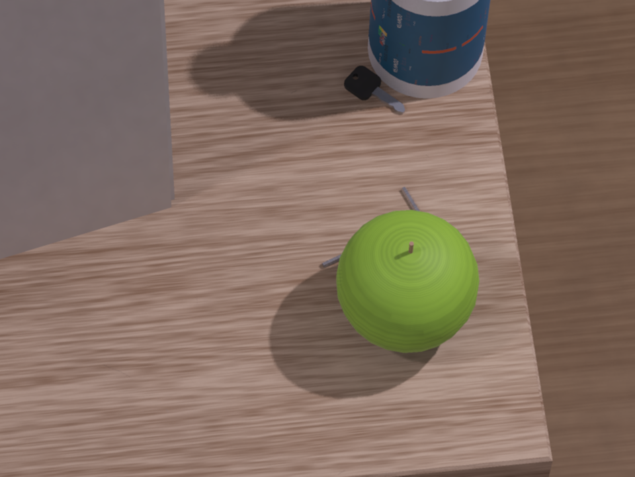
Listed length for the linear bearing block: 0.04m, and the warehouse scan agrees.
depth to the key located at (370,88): 1.74m.
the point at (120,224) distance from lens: 1.7m.
